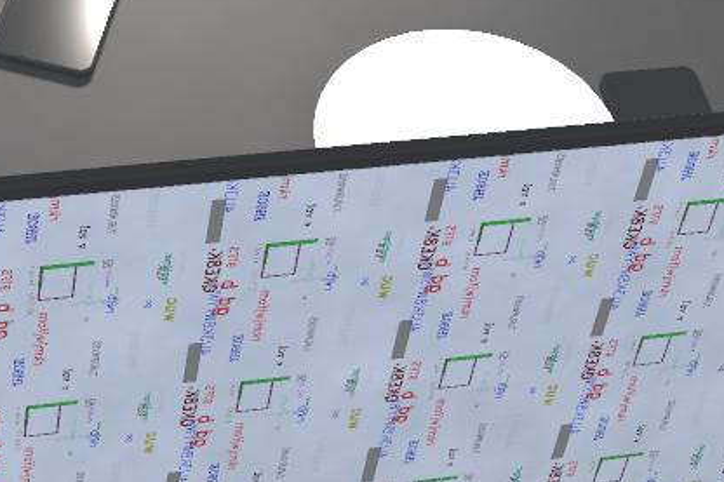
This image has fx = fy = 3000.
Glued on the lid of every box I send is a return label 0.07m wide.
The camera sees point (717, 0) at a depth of 2.23m.
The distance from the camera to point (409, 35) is 2.13m.
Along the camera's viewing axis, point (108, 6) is 2.12m out.
